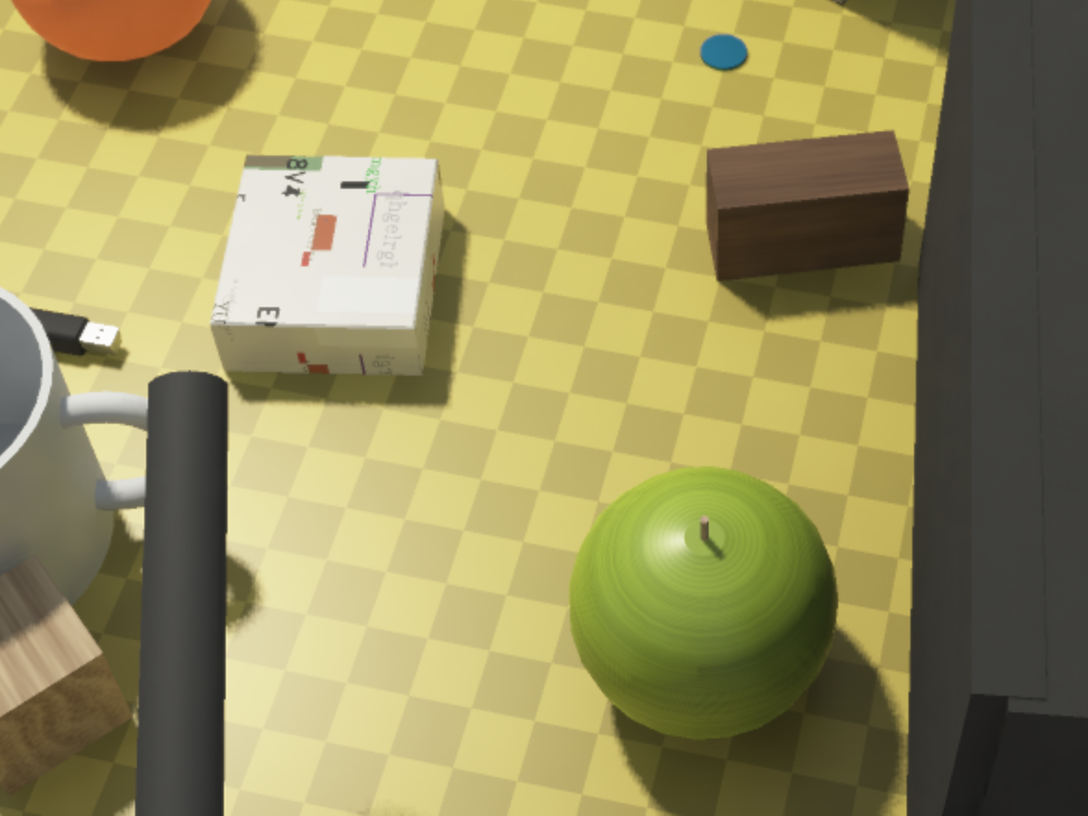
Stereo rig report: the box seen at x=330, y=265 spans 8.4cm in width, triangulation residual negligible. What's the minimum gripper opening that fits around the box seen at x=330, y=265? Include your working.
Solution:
Physical size ≈ 8.4 cm (given)
So the width is 8.4 cm.
